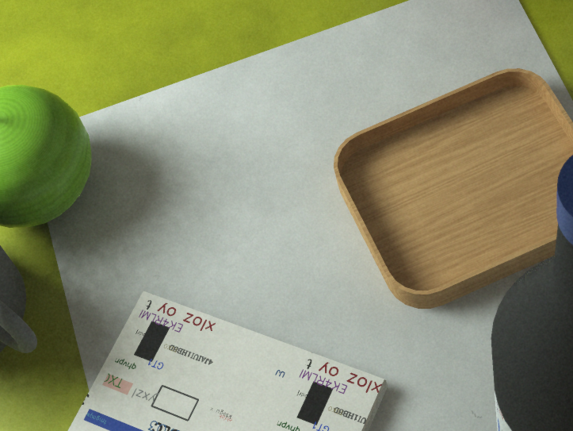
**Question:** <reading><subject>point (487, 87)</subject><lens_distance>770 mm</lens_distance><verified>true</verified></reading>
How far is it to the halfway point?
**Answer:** That comes to 385 mm.

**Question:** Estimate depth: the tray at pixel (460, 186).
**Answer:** That's 749 mm.

